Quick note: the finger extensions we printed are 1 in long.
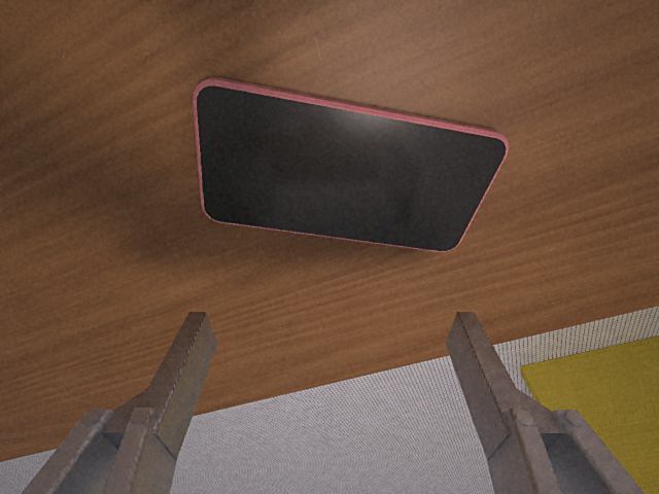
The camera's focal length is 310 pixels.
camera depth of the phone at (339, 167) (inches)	6
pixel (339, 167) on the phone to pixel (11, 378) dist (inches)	13
